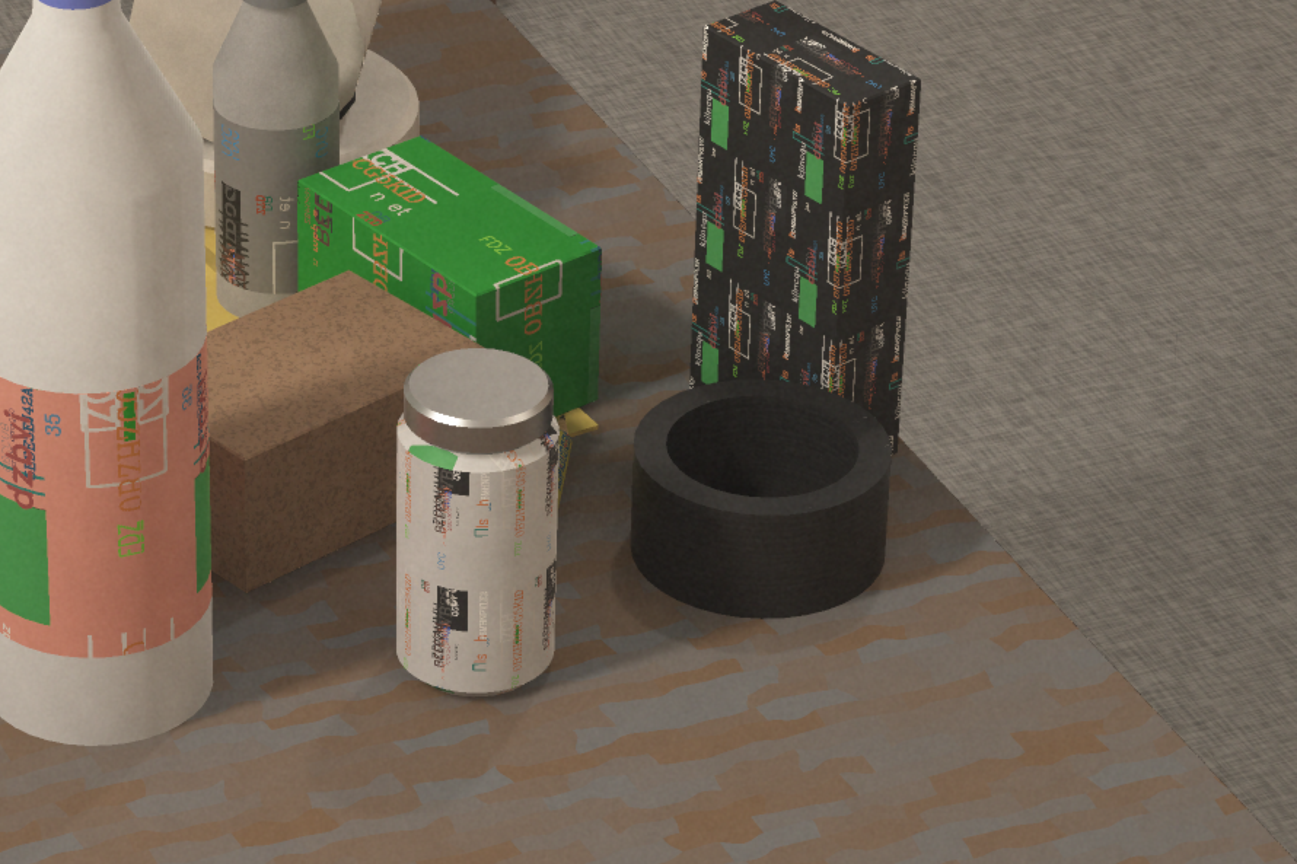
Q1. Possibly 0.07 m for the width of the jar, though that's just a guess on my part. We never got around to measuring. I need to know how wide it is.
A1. 0.06 m

